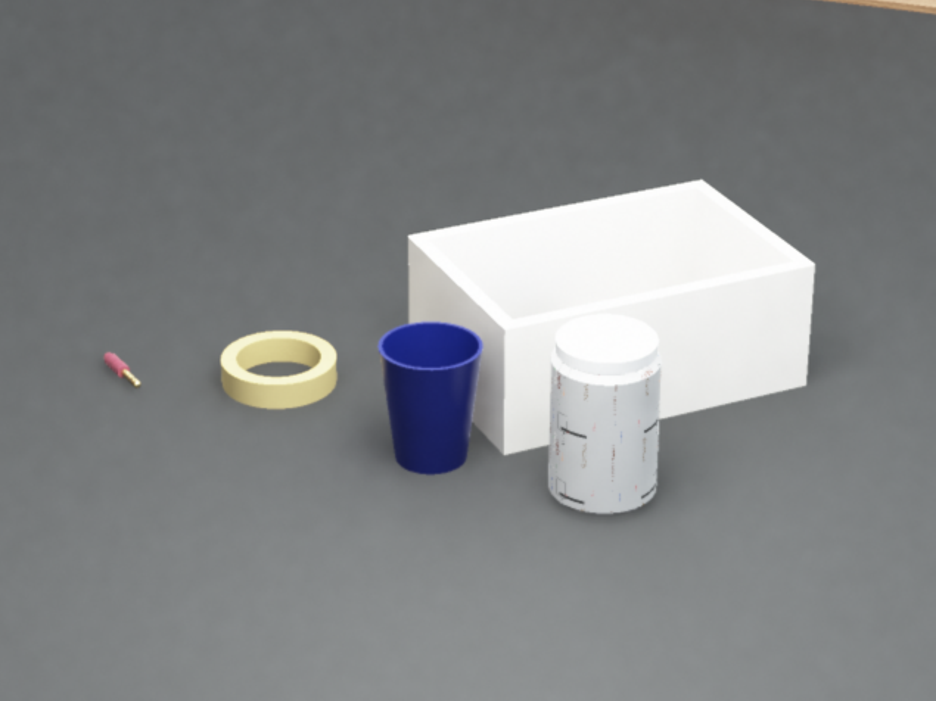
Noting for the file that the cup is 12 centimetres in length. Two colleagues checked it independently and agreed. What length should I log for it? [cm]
12 centimetres
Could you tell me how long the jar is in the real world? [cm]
15 centimetres
